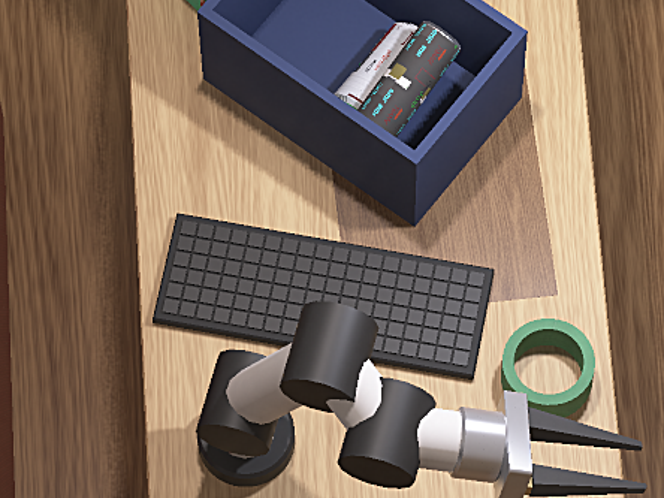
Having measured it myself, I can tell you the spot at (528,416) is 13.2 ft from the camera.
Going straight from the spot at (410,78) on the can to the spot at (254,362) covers 1.3 ft.
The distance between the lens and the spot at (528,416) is 13.2 ft.
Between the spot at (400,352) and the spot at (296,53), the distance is 1.3 ft.
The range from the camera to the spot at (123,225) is 17.4 ft.
